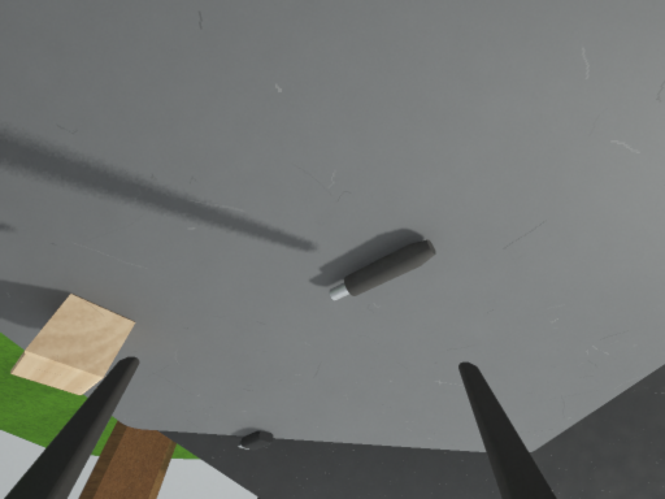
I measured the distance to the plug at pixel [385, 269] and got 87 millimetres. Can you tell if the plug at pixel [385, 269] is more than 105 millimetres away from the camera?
No.

